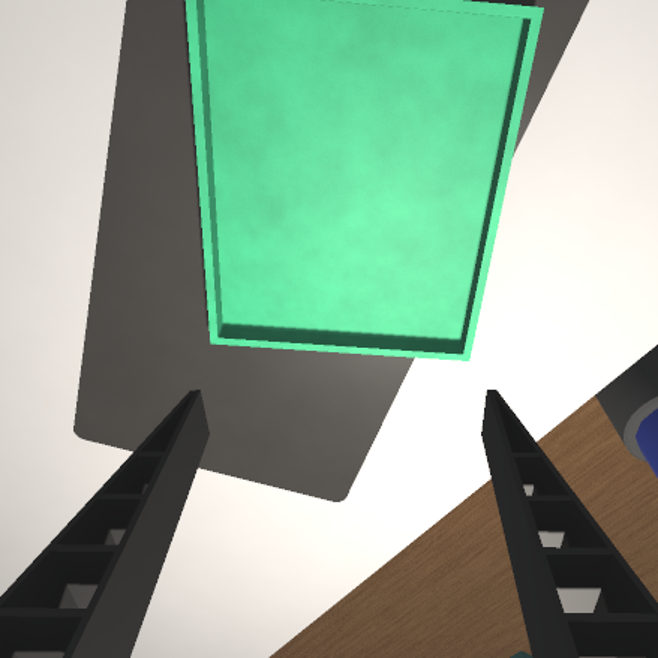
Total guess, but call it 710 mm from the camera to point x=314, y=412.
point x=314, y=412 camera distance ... 512 mm
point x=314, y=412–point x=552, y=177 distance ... 297 mm
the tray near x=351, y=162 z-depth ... 379 mm
